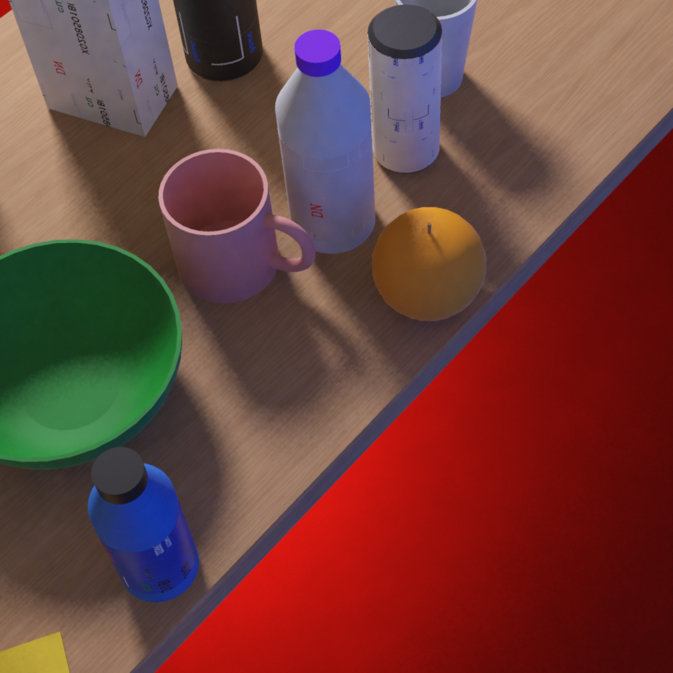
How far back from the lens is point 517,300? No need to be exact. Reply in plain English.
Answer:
Measured from the camera, point 517,300 is 176 cm away.
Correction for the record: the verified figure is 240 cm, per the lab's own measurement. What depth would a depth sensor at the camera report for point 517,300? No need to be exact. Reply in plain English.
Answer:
The distance from the camera to point 517,300 is 240 cm.
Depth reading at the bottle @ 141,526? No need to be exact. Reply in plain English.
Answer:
Relative to the camera, the bottle @ 141,526 sits at a depth of 101 cm.
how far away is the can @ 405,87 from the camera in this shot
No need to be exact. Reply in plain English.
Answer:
The distance from the camera to the can @ 405,87 is 125 cm.
